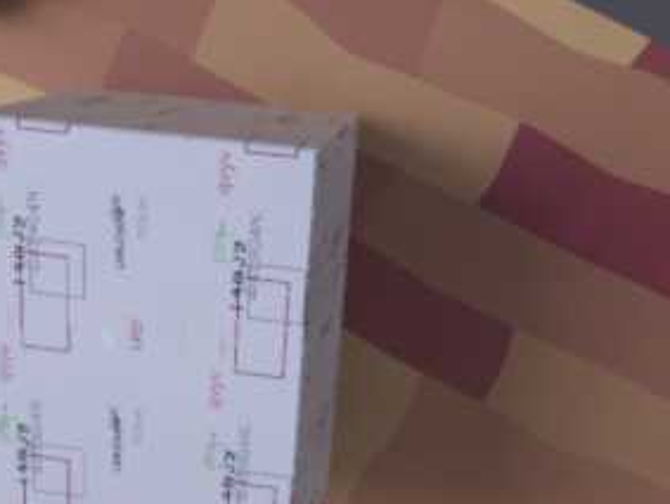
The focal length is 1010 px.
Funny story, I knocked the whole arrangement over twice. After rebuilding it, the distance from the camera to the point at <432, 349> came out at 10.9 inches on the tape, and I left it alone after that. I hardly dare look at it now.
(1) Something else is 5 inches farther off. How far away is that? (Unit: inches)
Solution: That comes to 15.9 inches.
